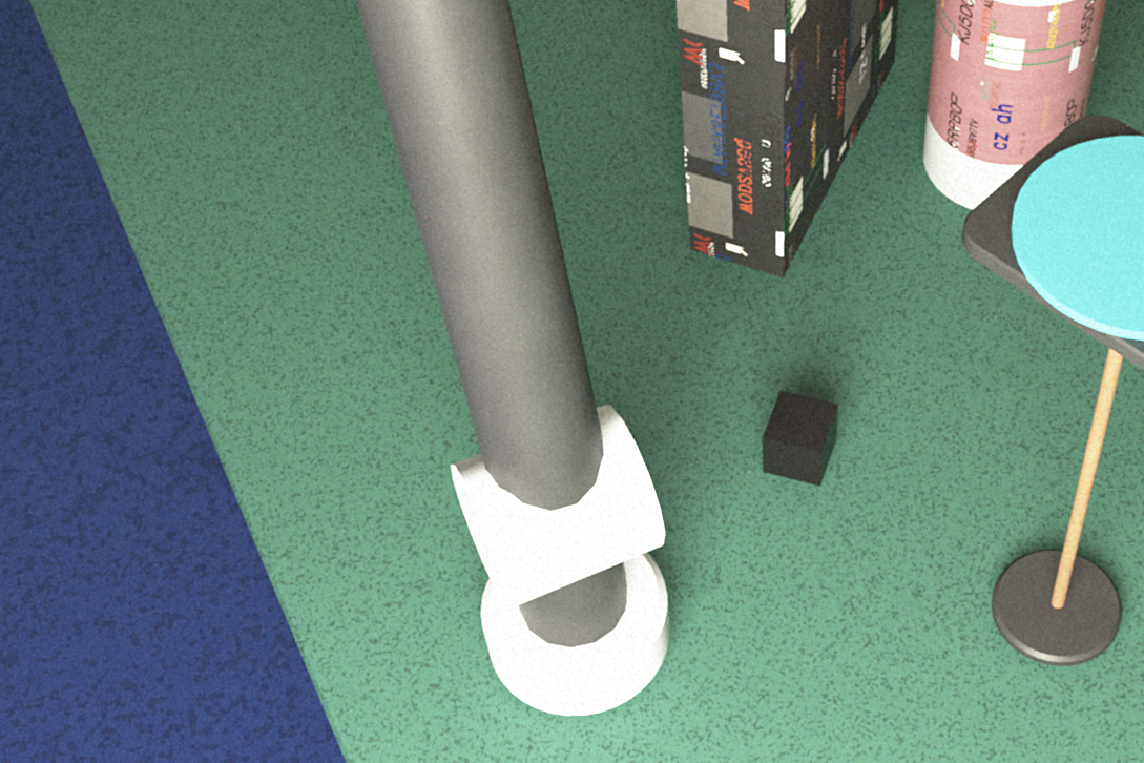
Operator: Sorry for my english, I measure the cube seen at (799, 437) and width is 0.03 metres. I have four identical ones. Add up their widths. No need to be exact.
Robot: 0.12 metres
